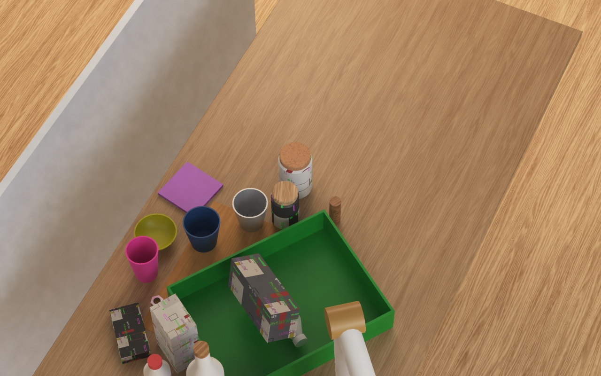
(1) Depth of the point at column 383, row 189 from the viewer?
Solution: 3.11 meters
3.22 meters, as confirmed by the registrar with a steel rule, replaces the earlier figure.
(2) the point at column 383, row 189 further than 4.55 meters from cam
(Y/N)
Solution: N
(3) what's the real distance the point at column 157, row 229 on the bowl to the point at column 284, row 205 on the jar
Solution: 0.33 meters
